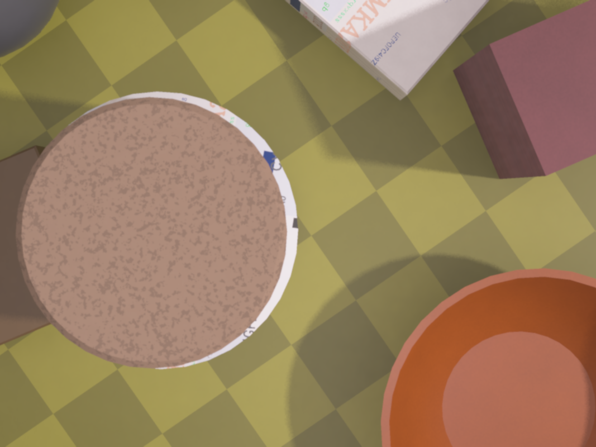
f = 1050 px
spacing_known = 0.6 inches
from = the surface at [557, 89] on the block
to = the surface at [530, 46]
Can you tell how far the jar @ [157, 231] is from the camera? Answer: Roughly 10.4 inches.
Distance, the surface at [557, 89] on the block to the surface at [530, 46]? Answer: 0.6 inches.
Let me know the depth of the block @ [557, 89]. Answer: Roughly 12.6 inches.
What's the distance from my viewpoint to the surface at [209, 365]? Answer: Roughly 15.3 inches.
